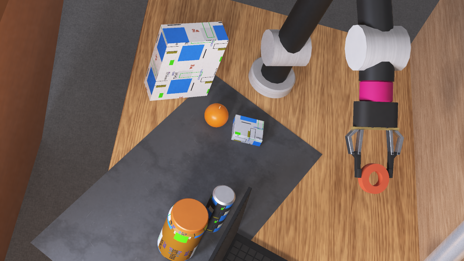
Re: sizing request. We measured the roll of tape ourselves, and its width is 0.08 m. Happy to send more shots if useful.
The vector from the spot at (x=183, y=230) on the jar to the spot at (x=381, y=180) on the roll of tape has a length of 0.55 m.
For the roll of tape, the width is 0.08 m.
